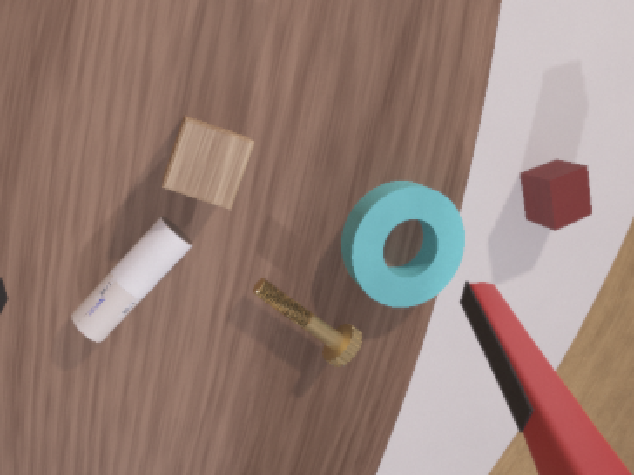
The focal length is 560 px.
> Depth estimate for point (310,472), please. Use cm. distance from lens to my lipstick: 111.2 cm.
Approximately 33.5 cm
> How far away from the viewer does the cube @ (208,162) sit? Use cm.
Approximately 23.8 cm
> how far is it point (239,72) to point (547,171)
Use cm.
Approximately 18.5 cm
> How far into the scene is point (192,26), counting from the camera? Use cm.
Approximately 25 cm
